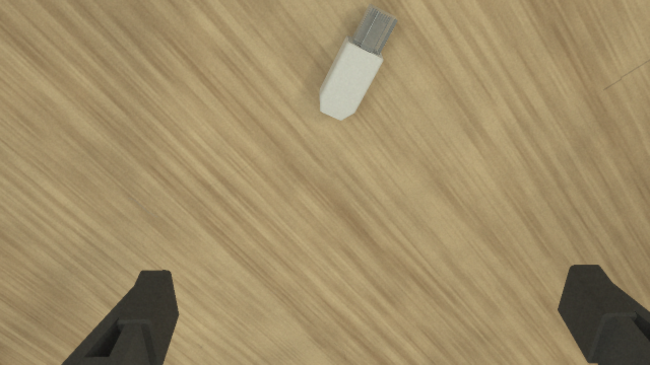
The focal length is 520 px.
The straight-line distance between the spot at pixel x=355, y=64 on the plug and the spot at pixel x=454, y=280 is 0.13 m.
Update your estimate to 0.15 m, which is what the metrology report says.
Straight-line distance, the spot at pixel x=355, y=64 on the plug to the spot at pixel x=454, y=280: 0.15 m.
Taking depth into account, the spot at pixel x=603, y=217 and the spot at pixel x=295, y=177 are 0.17 m apart.
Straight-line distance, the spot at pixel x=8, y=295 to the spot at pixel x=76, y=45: 0.17 m.
